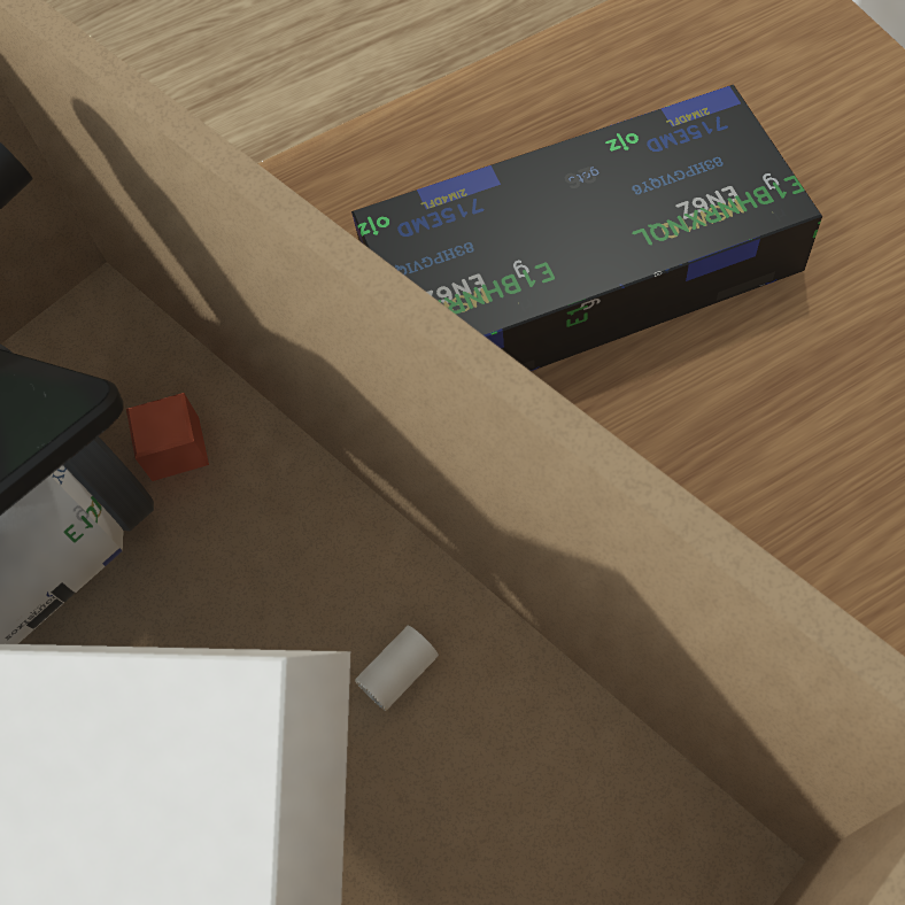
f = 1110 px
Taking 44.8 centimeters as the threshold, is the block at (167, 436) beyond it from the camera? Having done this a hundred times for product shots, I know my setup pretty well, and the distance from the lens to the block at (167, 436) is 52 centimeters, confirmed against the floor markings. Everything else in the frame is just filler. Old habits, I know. Yes.
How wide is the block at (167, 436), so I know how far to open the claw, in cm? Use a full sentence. Edge to edge, the block at (167, 436) spans 3.1 centimeters.
